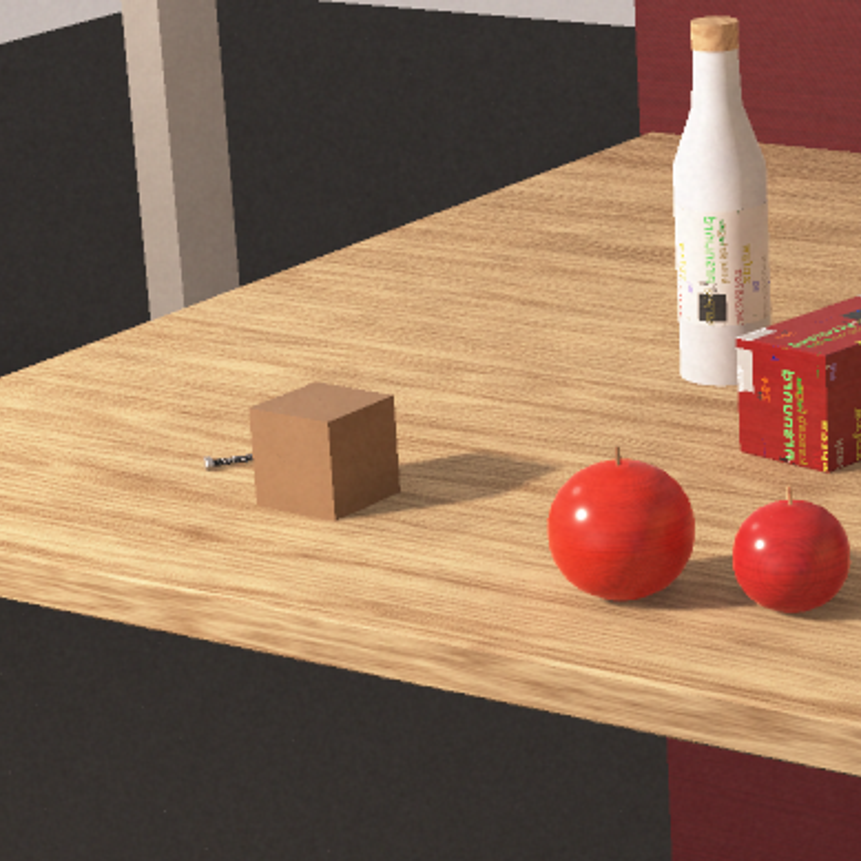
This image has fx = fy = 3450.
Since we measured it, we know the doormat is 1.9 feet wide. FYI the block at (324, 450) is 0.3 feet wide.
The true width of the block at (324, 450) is 0.3 feet.
